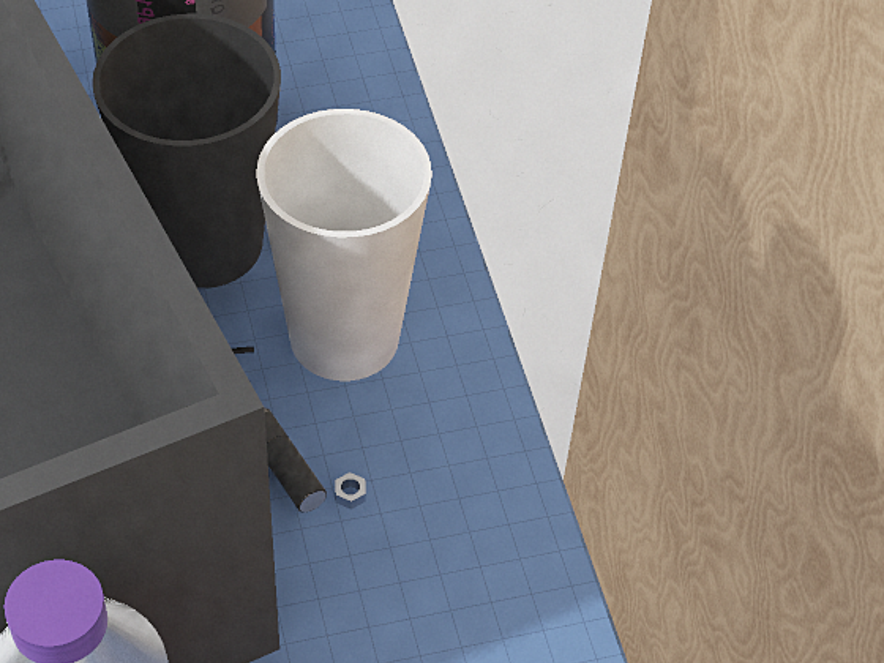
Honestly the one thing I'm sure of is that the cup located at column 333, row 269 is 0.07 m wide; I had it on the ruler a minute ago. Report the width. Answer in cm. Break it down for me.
True size = 7.0 cm (your figure)
Answer: 7.0 cm
